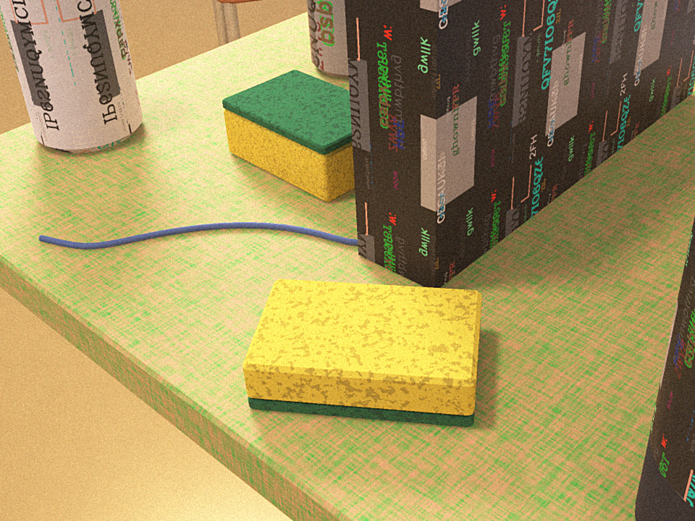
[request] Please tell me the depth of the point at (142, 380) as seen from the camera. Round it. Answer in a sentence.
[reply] I'd estimate 43 cm.
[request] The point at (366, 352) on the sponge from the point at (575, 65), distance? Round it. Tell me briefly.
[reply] Estimated: 21 cm.
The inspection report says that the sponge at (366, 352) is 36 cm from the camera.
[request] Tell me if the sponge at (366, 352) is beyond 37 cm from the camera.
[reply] no
